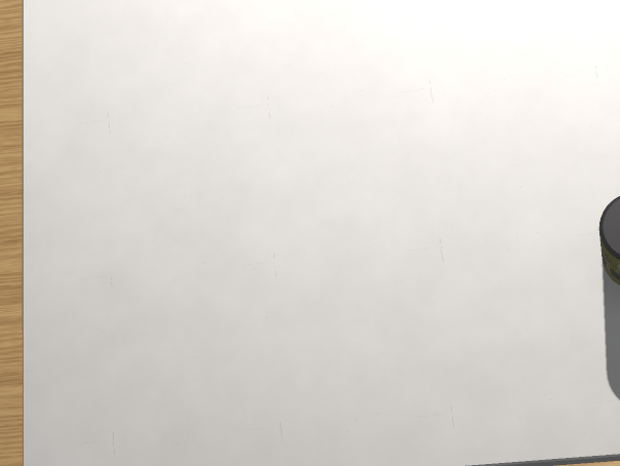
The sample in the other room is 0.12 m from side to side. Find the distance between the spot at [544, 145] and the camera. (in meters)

2.1

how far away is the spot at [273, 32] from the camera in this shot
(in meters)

2.19

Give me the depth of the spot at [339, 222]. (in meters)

2.11

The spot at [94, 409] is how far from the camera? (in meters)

2.1

